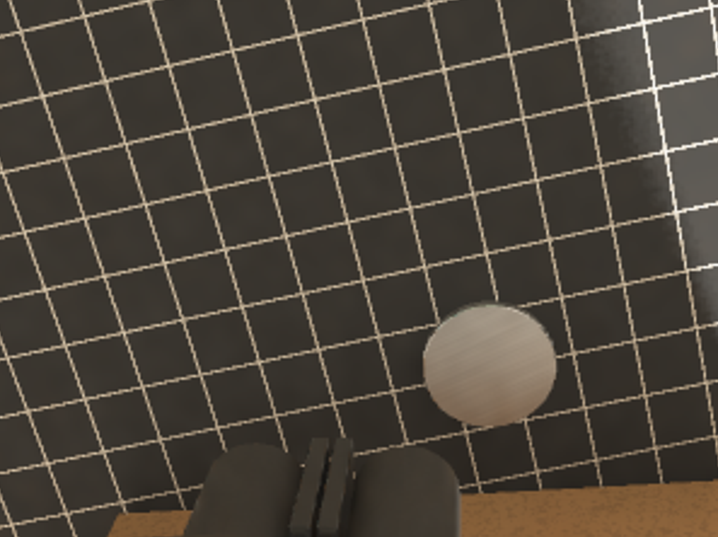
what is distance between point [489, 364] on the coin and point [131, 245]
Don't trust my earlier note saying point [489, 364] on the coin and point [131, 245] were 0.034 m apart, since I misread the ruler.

about 0.058 m

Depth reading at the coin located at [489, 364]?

about 0.167 m

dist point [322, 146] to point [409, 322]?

about 0.031 m

